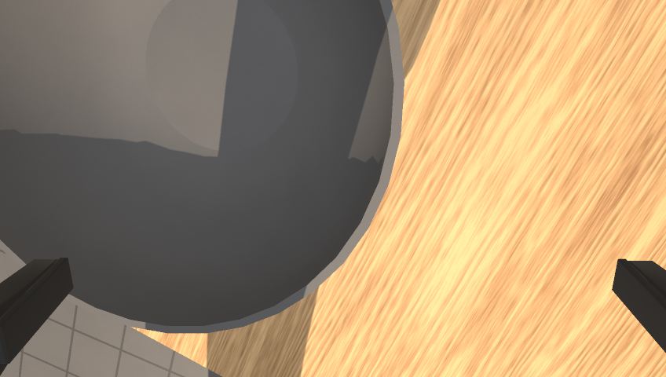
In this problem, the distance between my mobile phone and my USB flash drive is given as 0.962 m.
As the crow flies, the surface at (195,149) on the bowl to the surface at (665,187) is 0.193 m.
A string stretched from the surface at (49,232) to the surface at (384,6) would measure 0.161 m.
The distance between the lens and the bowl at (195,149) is 0.257 m.
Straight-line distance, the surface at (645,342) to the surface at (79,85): 0.263 m.
